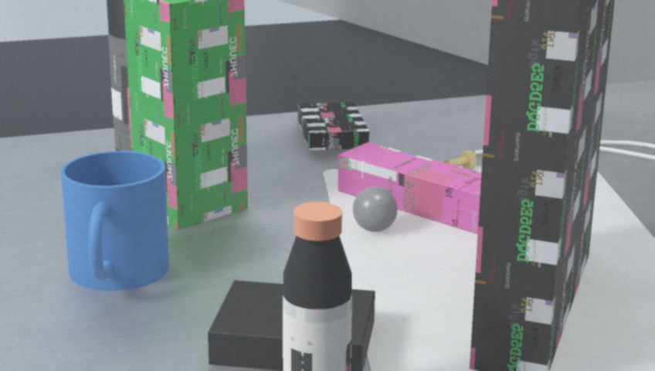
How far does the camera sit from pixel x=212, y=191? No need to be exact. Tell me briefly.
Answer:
About 105 cm from the camera.
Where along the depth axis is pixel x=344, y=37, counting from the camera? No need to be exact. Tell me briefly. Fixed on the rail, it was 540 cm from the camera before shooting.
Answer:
Depth: 540 cm.
